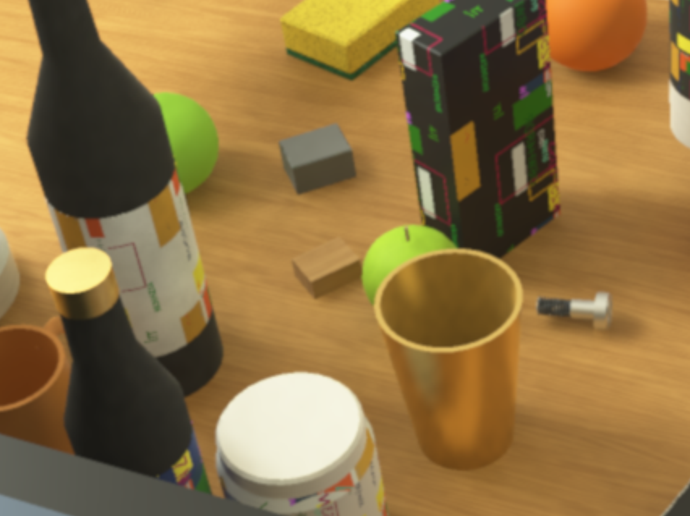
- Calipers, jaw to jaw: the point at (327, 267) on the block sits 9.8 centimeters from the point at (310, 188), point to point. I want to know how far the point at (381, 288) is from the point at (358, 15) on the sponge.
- Straight line: 38.6 centimeters.
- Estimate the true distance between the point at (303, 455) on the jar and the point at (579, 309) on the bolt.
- Straight line: 24.4 centimeters.
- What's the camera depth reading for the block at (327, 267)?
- That's 107.4 centimeters.
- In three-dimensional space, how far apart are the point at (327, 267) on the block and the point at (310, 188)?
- 9.8 centimeters
